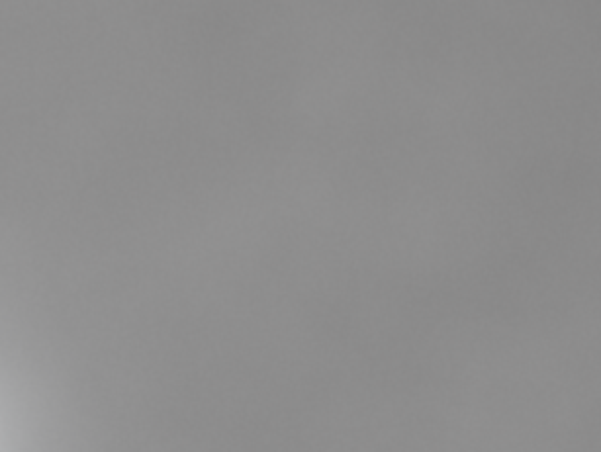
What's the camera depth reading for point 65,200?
6 inches

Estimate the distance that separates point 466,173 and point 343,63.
1.1 inches

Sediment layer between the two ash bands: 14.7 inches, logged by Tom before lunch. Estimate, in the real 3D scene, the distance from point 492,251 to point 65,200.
2.8 inches

